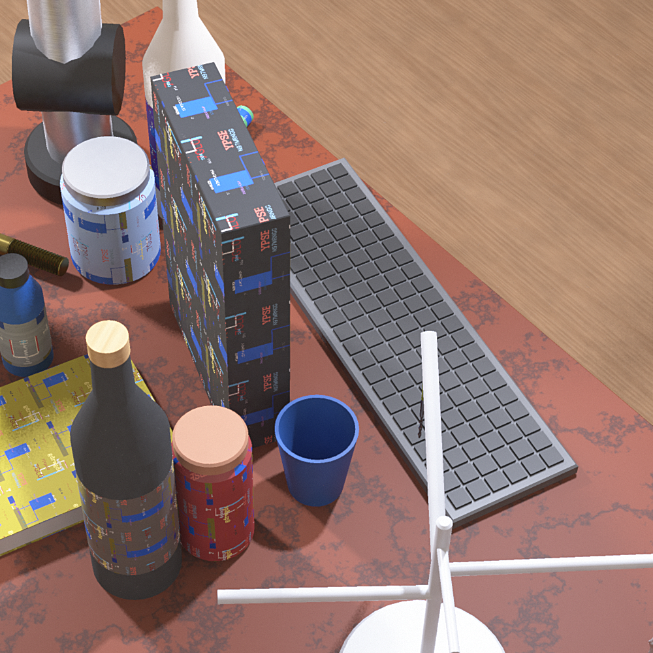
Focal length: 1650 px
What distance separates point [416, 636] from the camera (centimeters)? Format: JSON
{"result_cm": 134}

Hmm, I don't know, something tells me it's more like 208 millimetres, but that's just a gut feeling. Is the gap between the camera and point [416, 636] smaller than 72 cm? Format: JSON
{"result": false}

